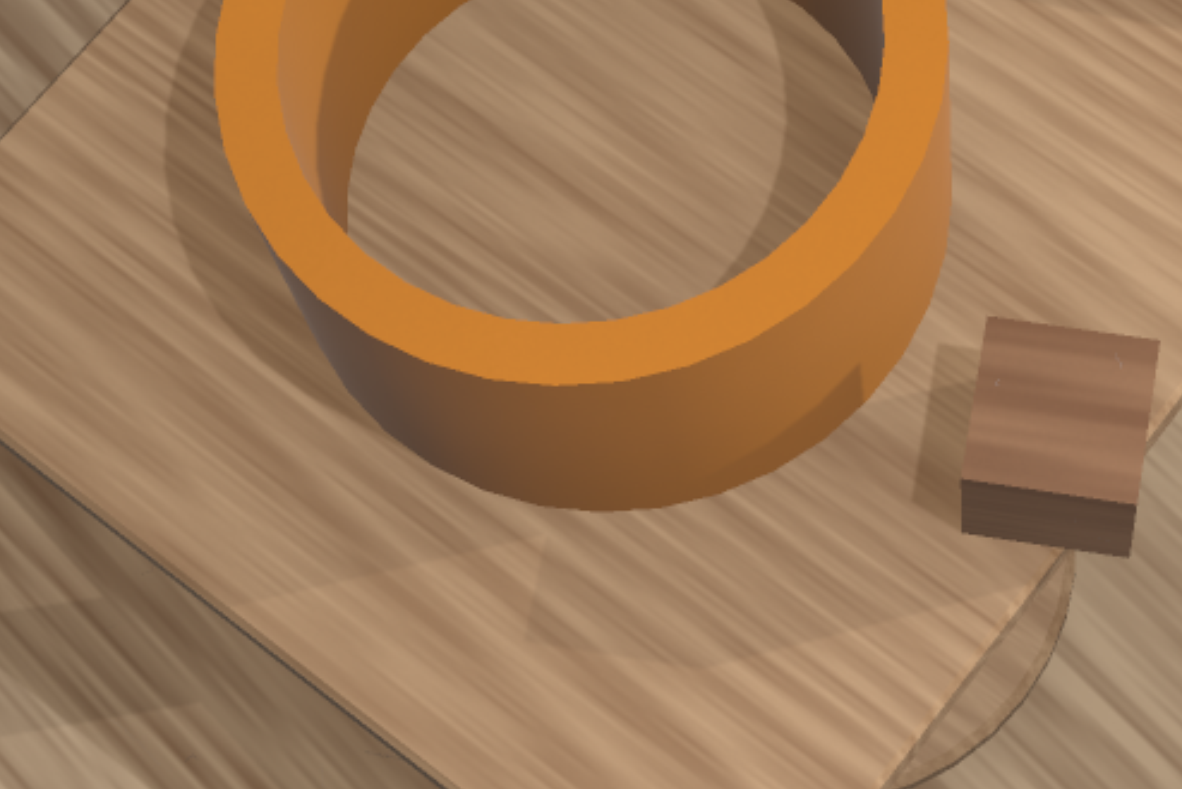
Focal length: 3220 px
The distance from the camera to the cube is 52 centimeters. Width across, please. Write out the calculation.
Depth = 52.0 cm, as given
Opposite edges: (968, 424), (1144, 449)
Apparent size = √((1144 - 968)² + (449 - 424)²) = 178 px
True size = depth × apparent size / focal length = 52.0 × 178 / 3220 = 2.9 cm
